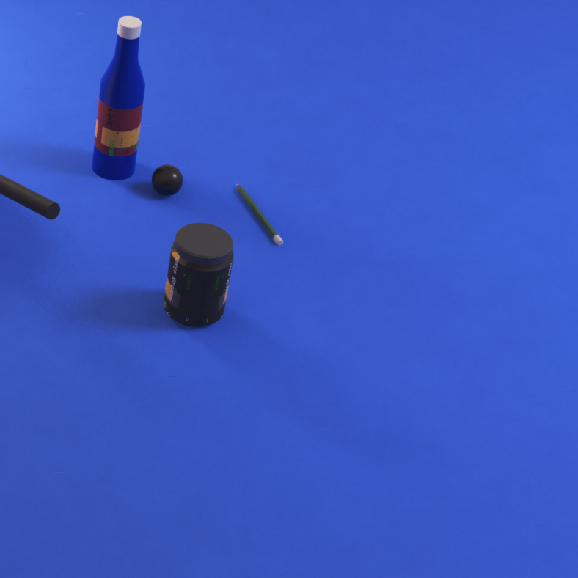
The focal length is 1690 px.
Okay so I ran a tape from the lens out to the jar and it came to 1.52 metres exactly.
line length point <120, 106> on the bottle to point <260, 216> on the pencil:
0.18 metres
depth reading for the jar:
1.52 metres
